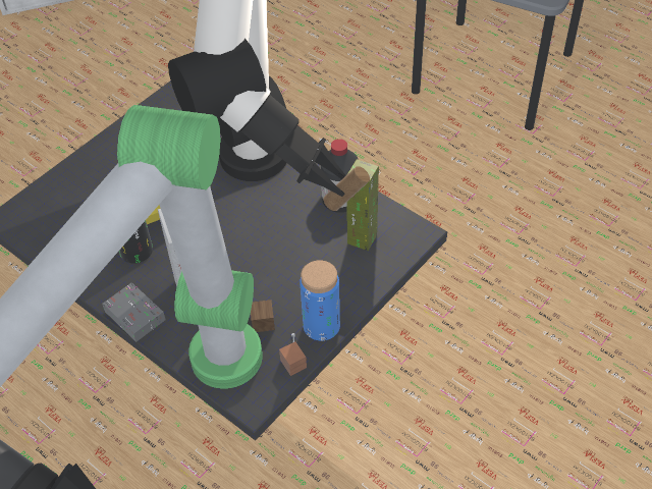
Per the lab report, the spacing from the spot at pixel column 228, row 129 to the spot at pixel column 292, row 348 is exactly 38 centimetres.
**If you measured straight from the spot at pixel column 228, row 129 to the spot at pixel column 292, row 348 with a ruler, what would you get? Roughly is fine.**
Taking depth into account, the spot at pixel column 228, row 129 and the spot at pixel column 292, row 348 are 38 centimetres apart.

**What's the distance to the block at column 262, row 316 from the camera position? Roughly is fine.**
The depth at the block at column 262, row 316 is 139 centimetres.

